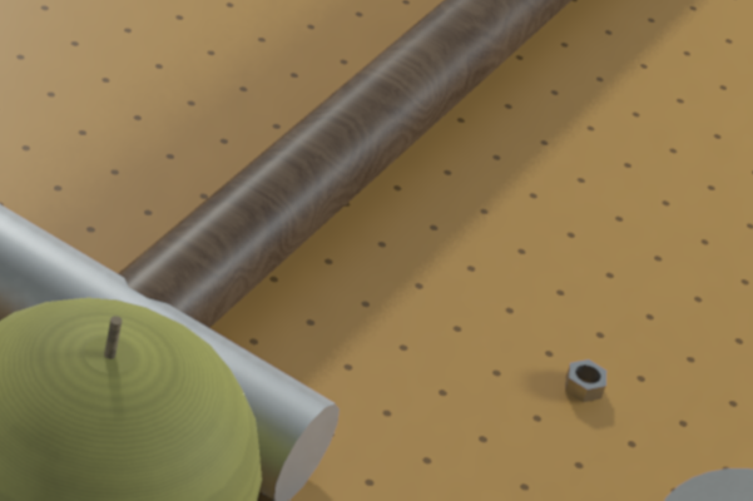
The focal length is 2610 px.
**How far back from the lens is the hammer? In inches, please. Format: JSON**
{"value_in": 26.8}

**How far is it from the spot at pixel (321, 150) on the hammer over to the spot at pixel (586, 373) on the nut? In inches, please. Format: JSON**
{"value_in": 3.5}

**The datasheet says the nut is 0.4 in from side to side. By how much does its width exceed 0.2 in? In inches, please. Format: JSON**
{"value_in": 0.2}

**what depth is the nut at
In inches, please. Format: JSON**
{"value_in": 25.8}

